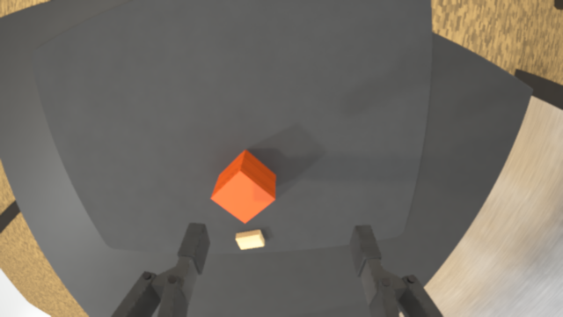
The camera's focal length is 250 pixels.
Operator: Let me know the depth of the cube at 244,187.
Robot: 19.1 centimeters
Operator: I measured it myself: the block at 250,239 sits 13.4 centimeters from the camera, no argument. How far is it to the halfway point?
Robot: 6.7 centimeters
